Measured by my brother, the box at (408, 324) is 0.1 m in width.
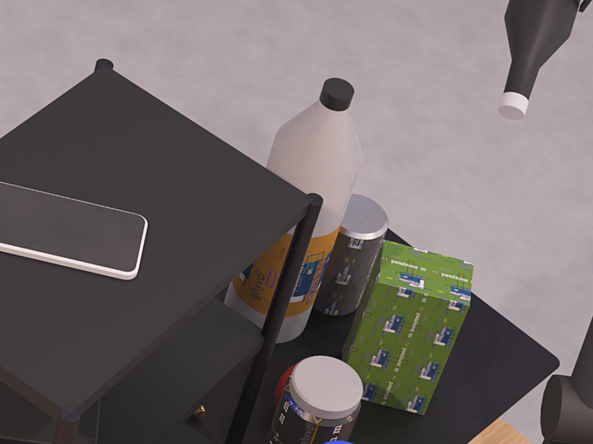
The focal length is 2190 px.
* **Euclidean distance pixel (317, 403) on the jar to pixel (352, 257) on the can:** 0.3 m
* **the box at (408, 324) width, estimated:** 0.1 m
